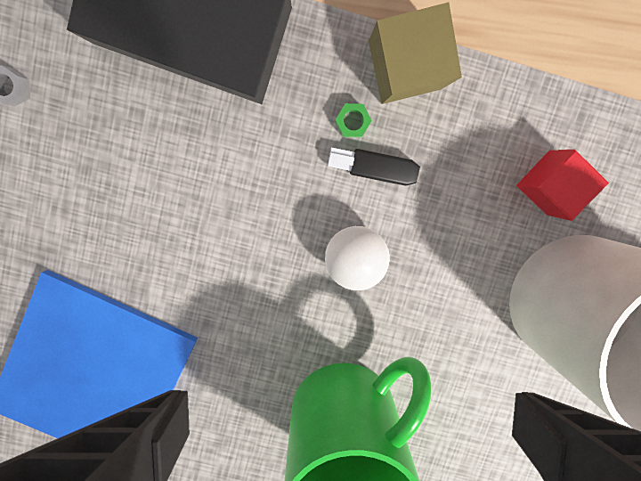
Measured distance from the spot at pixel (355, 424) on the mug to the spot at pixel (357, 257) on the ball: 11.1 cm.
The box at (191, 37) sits 28.3 cm from the camera.
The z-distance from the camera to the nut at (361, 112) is 31.6 cm.
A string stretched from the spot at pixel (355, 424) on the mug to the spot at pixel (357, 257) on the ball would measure 11.1 cm.
